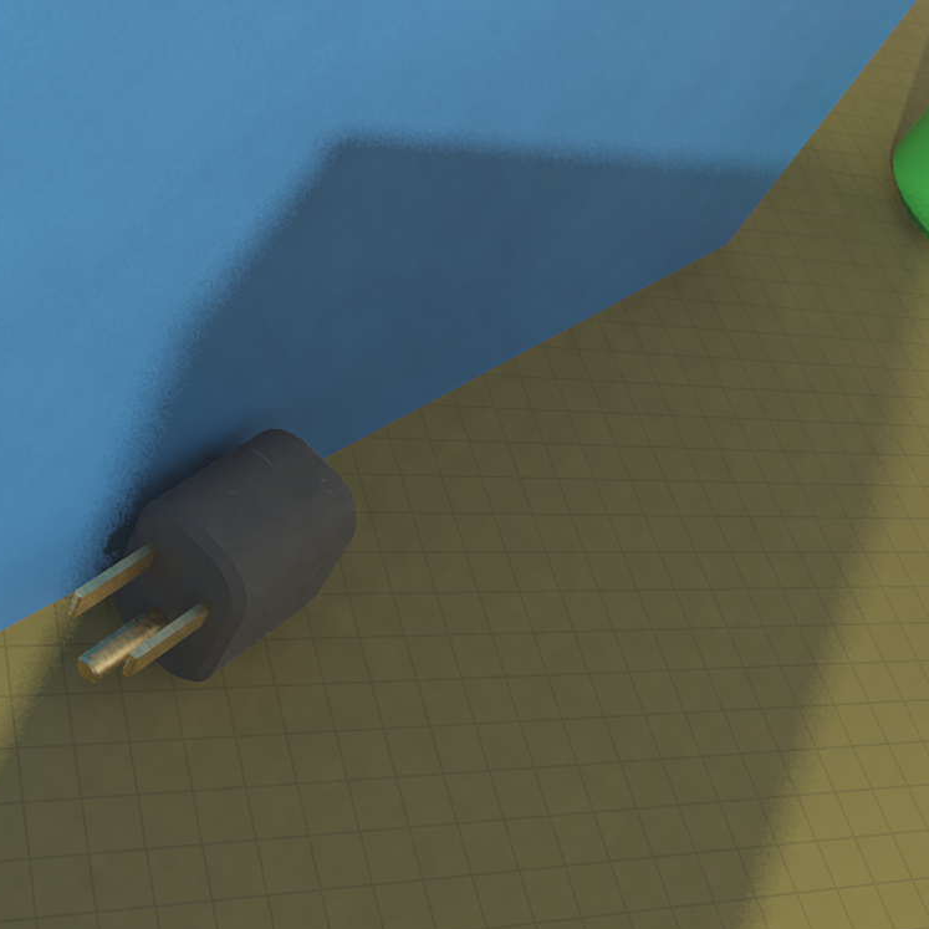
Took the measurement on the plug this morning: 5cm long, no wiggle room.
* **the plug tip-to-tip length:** 5cm.
